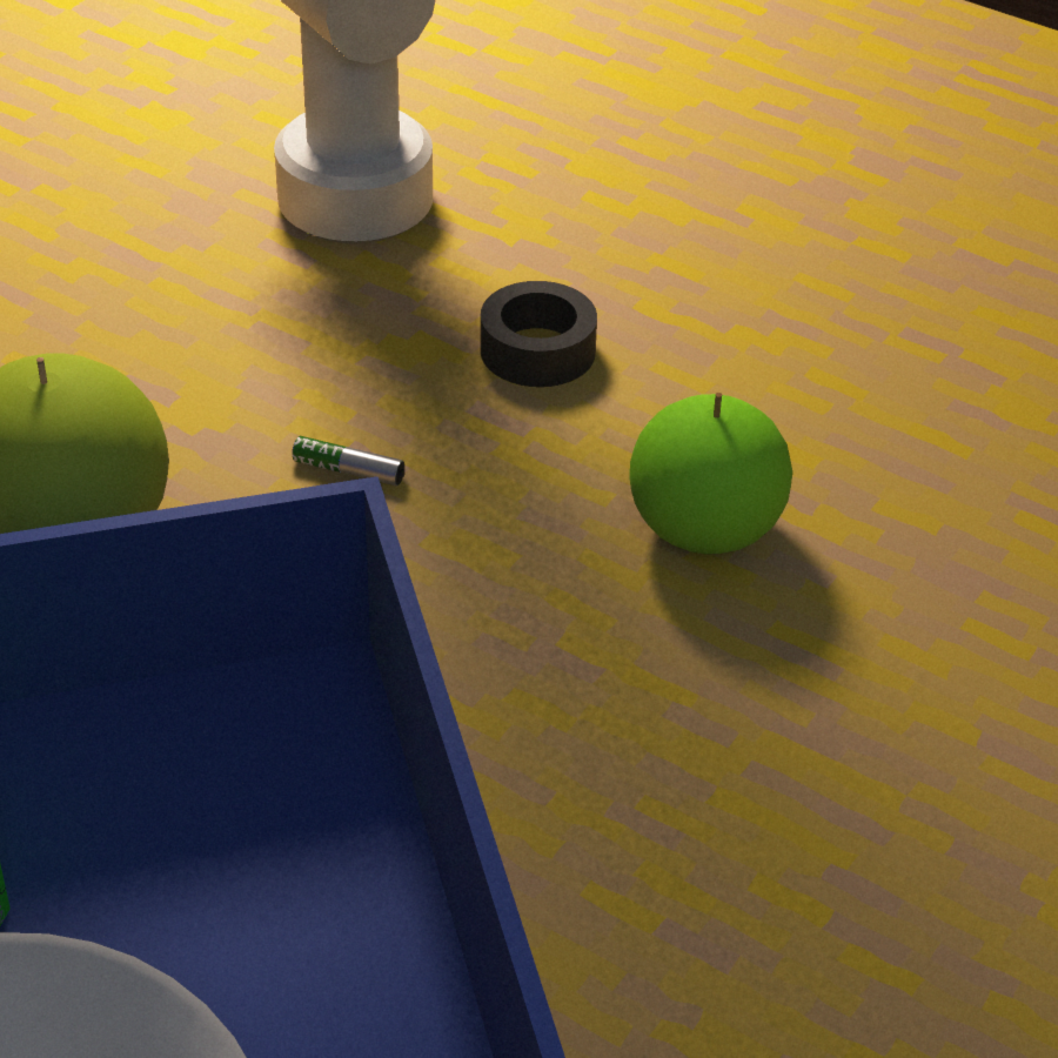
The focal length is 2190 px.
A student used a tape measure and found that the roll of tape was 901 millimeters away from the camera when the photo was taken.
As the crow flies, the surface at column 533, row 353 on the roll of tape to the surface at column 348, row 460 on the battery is 94 millimeters.
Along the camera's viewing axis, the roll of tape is 901 millimeters out.
